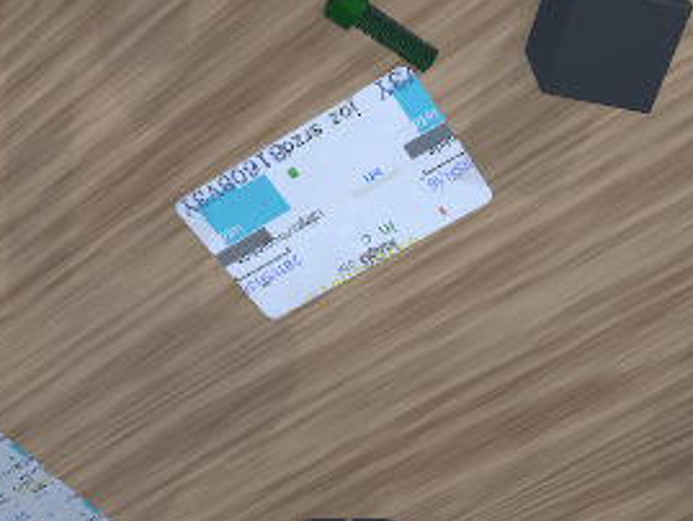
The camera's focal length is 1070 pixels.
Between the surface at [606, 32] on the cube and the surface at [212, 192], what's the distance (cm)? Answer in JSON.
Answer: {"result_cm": 12.8}
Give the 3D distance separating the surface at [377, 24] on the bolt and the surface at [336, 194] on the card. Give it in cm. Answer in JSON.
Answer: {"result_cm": 6}
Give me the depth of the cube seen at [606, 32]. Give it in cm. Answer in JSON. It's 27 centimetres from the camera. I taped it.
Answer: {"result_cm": 27}
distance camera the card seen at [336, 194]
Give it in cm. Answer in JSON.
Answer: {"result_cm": 32.7}
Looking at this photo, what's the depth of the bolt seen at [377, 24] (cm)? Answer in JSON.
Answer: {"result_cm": 28.9}
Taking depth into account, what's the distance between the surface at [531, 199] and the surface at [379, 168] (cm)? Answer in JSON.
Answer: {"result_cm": 4.9}
